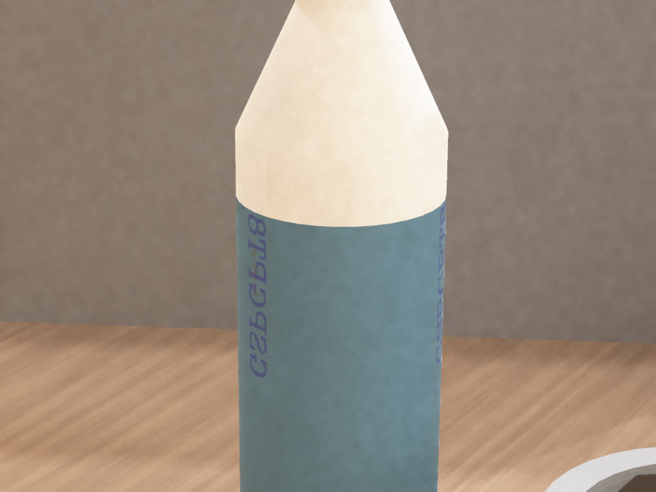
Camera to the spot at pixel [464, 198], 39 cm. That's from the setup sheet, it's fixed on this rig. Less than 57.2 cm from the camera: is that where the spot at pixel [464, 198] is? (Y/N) Y
